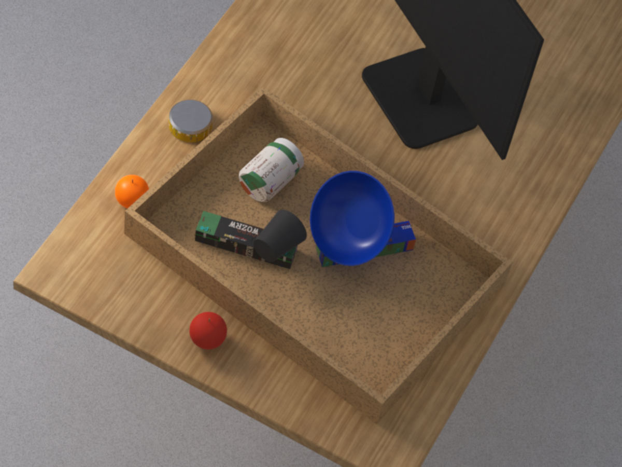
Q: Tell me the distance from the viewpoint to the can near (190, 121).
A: About 11.5 feet
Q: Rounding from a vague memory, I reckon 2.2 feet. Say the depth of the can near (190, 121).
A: About 11.5 feet
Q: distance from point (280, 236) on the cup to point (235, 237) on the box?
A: About 0.4 feet
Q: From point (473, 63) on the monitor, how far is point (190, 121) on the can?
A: About 1.8 feet
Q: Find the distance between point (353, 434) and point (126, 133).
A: About 4.7 feet
